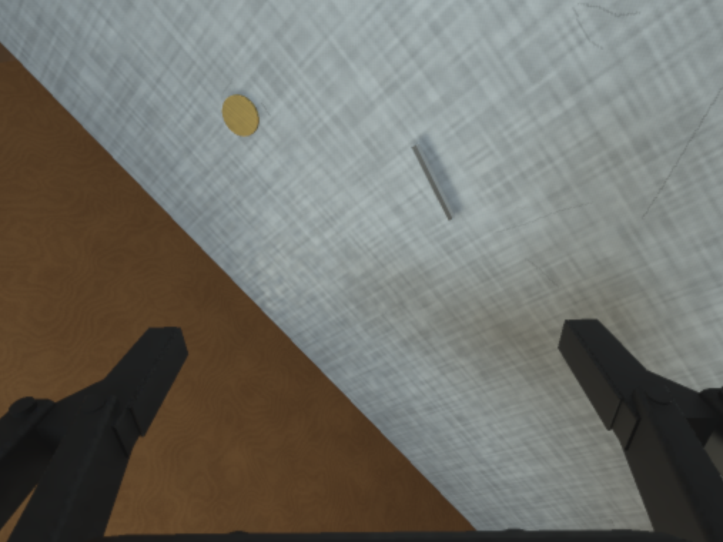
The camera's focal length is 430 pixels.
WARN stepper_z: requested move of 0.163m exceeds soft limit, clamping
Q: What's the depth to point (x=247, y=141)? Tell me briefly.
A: Around 0.252m.
